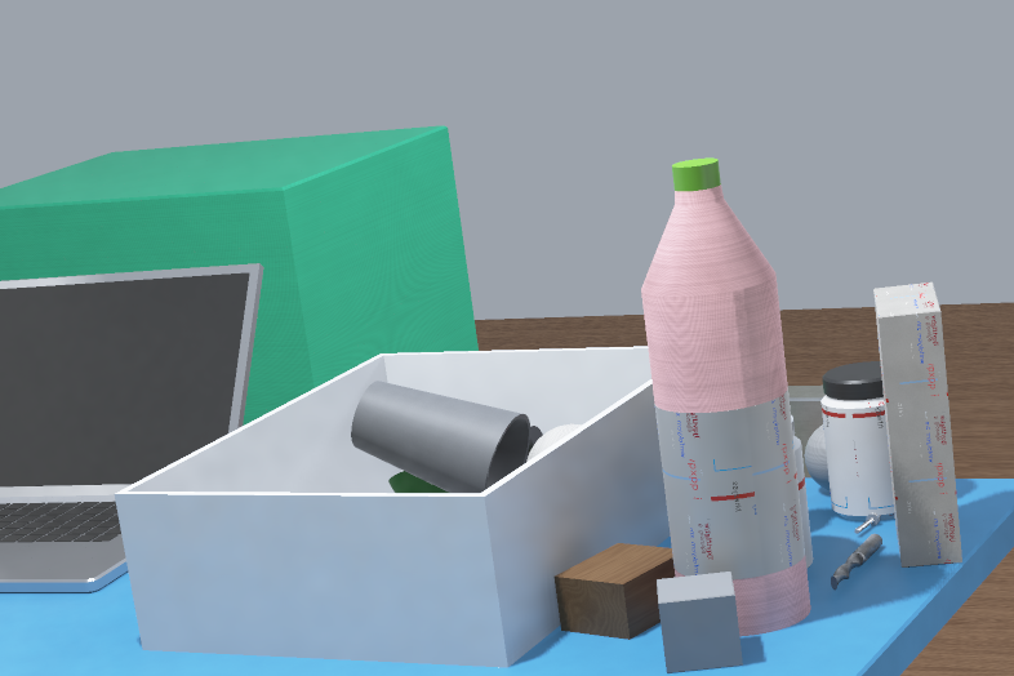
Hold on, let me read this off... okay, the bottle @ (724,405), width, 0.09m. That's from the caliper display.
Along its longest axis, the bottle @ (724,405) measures 0.33m.
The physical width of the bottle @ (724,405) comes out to 0.09m.
